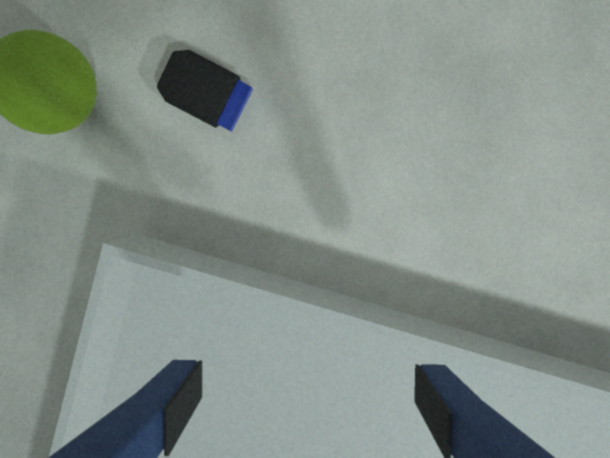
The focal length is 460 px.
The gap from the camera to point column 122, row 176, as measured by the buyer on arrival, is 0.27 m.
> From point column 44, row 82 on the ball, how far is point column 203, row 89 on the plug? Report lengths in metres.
0.08
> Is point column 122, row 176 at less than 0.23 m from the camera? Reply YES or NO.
NO
